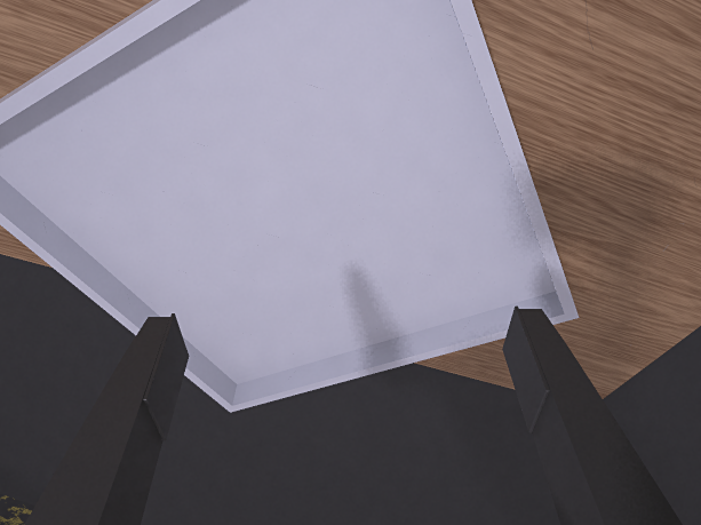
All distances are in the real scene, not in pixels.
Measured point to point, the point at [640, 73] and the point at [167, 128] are 209 millimetres apart.
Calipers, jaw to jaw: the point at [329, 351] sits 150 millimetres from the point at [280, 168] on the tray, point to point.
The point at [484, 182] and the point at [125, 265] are 212 millimetres apart.
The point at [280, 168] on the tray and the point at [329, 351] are 150 millimetres apart.
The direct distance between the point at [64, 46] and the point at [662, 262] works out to 326 millimetres.
